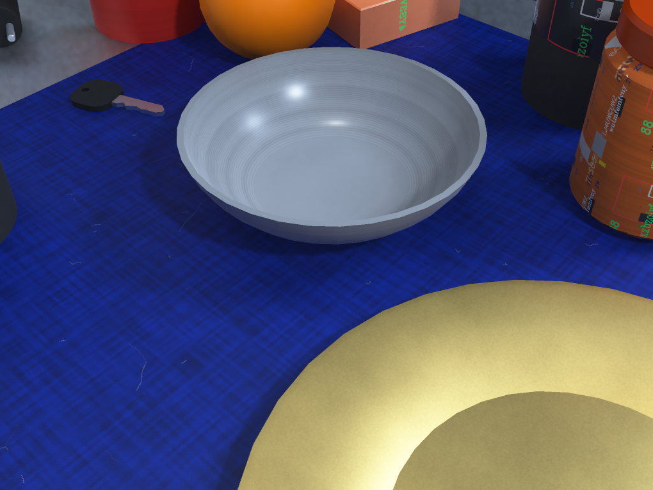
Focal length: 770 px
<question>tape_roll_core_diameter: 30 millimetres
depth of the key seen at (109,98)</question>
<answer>418 millimetres</answer>
